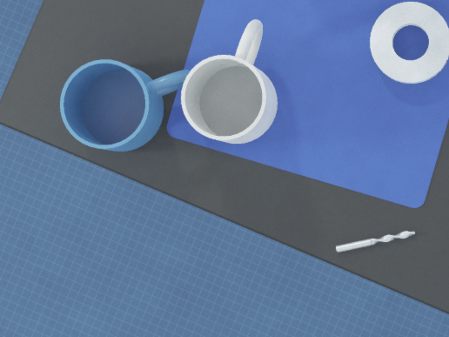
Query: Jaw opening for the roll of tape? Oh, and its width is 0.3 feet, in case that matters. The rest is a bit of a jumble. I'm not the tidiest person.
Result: 0.3 feet
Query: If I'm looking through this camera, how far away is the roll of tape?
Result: 8.8 feet
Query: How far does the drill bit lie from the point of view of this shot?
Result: 8.8 feet
